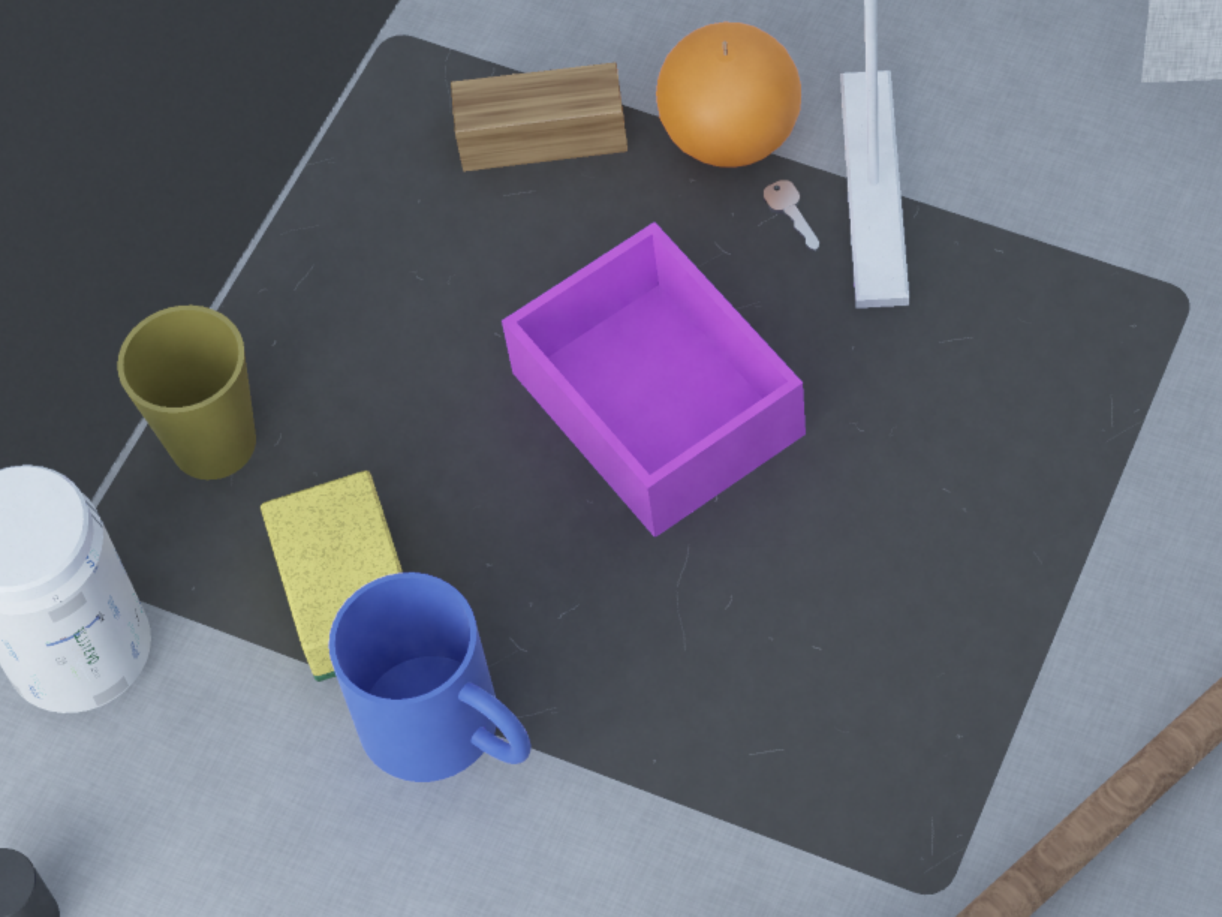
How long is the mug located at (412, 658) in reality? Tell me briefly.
It comes to about 0.11 m.
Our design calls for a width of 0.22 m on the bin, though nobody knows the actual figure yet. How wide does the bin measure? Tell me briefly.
0.15 m wide.
